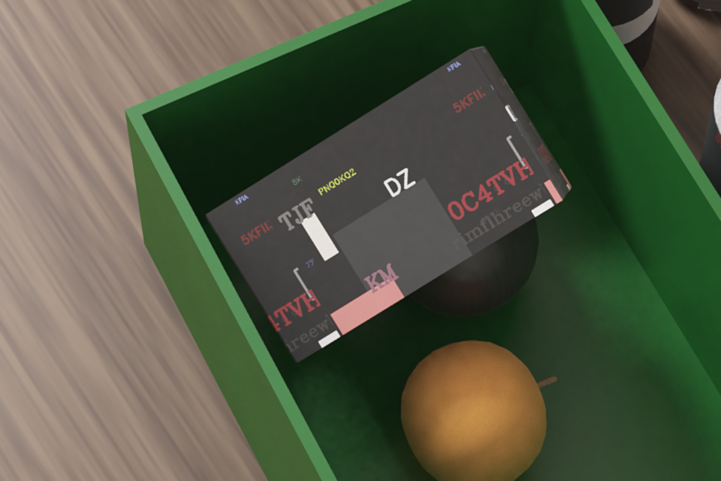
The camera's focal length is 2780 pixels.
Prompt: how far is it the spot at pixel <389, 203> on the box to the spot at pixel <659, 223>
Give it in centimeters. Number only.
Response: 14.2

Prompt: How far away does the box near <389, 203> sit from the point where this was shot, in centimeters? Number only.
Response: 111.9

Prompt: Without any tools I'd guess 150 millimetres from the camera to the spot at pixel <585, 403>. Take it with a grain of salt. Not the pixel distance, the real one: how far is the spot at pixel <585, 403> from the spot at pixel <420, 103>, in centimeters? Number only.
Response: 17.8

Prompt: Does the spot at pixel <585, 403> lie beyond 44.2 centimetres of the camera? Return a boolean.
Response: true

